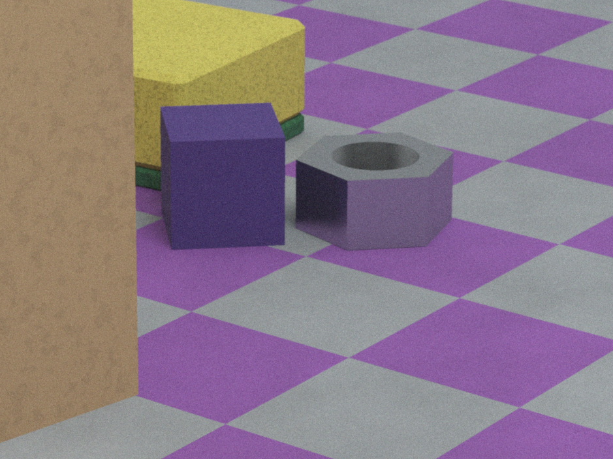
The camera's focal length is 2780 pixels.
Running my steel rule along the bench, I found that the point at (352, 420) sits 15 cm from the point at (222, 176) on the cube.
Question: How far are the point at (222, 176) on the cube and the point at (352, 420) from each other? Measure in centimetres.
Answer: 15

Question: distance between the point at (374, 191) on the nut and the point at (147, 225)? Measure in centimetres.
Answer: 8.4

